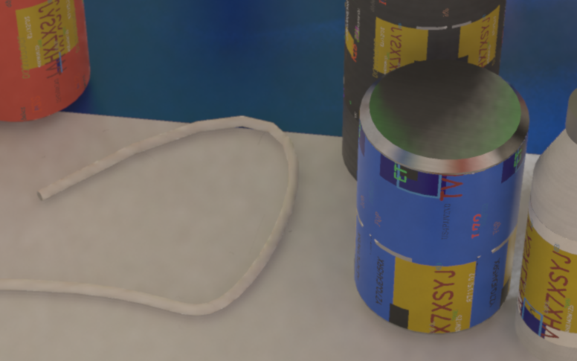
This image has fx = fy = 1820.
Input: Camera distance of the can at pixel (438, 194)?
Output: The can at pixel (438, 194) sits 773 millimetres from the camera.
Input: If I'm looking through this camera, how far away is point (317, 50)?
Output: In camera coordinates, point (317, 50) has a depth of 987 millimetres.
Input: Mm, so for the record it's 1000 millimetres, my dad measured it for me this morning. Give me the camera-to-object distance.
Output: Point (317, 50) sits 1000 millimetres from the camera.
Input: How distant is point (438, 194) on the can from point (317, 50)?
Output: Point (438, 194) on the can and point (317, 50) are 236 millimetres apart.
